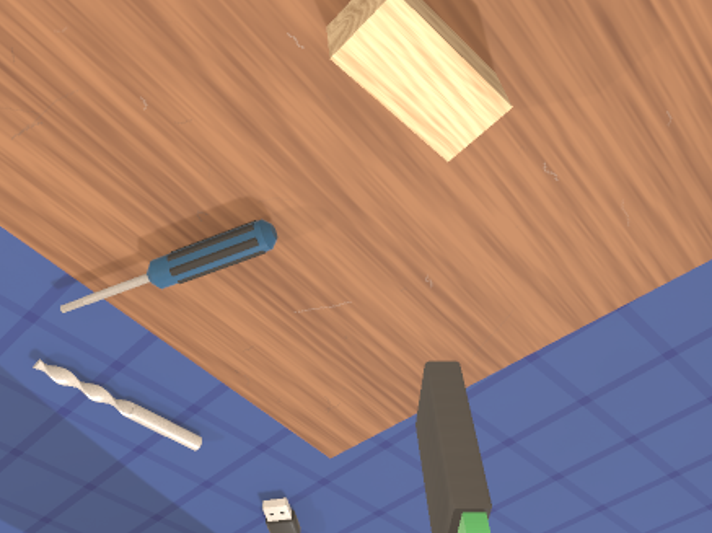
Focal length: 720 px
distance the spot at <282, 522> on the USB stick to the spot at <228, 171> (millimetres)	199
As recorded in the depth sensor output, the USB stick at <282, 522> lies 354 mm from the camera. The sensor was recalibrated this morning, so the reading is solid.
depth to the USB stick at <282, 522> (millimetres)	354
